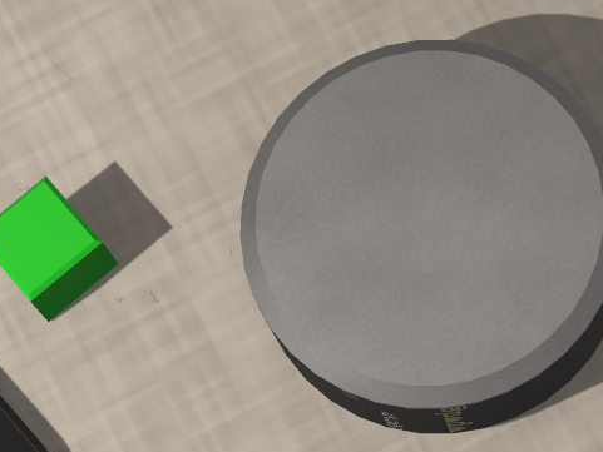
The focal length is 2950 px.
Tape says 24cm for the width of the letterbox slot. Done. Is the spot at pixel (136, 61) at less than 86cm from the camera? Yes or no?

Yes.

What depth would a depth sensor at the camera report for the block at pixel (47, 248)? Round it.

Somewhere near 67cm.

